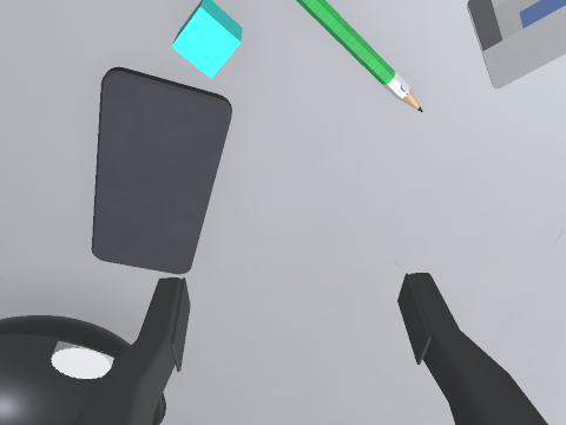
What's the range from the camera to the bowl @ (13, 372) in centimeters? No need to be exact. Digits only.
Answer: 38
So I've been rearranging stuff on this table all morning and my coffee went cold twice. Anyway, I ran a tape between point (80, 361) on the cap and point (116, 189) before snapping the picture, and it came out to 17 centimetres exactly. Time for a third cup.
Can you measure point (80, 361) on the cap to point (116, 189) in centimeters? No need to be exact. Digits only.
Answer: 17
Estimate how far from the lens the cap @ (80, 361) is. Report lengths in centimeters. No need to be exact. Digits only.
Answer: 34
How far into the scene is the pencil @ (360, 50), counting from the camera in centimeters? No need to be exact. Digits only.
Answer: 21
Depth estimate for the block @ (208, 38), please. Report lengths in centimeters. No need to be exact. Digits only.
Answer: 19
